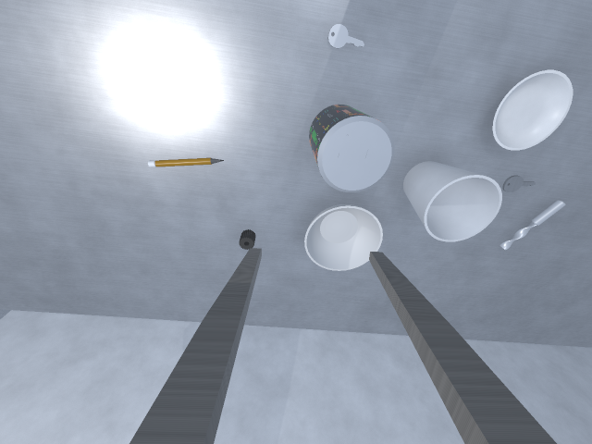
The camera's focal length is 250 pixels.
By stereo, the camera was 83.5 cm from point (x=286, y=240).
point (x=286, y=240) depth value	83.5 cm
